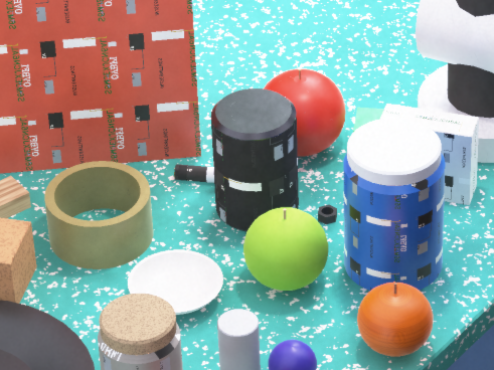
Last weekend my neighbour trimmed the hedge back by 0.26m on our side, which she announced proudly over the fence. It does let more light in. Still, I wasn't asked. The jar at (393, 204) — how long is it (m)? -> Approximately 0.14m.
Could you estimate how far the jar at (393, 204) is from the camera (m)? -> Looks like 1.8m.
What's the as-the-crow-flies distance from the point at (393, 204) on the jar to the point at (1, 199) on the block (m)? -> They're about 0.38m apart.
